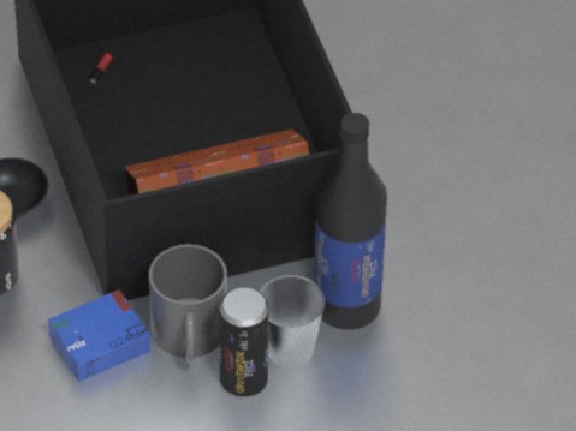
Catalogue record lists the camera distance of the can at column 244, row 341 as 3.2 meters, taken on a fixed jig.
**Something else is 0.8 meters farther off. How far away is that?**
4 meters

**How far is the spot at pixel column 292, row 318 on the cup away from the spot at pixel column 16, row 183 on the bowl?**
0.35 meters

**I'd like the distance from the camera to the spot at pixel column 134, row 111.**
3.52 meters

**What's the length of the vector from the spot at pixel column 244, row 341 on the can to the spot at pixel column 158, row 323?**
0.12 meters

